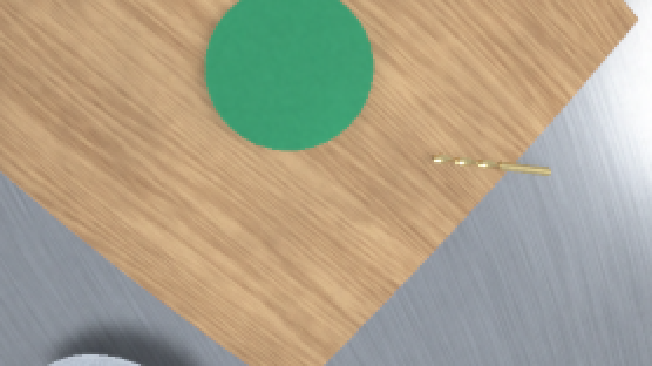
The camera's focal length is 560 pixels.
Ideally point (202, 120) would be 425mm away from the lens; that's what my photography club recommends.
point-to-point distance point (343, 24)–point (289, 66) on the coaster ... 39mm
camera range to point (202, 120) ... 326mm
